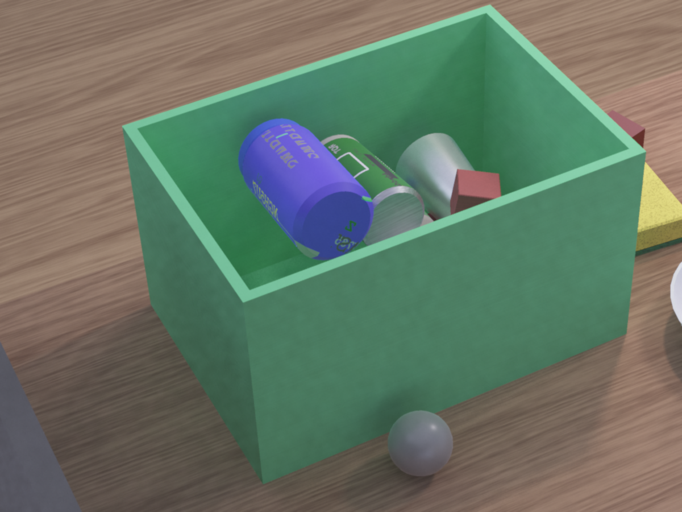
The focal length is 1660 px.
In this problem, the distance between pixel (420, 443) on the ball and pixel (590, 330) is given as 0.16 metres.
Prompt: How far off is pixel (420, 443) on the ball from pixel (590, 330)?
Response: 0.16 metres.

